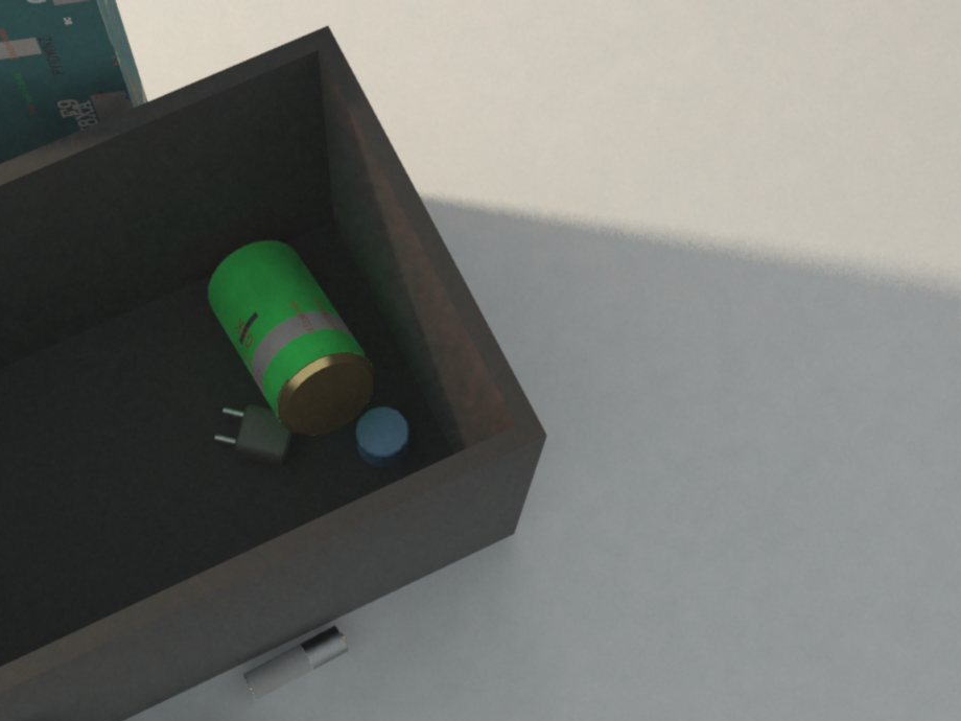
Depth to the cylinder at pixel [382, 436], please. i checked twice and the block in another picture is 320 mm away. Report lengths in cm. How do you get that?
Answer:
True size ≈ 3.3 cm
Edge pixels: (356, 436), (407, 436)
Size in the image = 407 - 356 = 51 px
Focal length ≈ 1500 px
Distance from the camera = focal length * true size / size in the image = 1500 * 3.3 / 51 = 97.1 cm
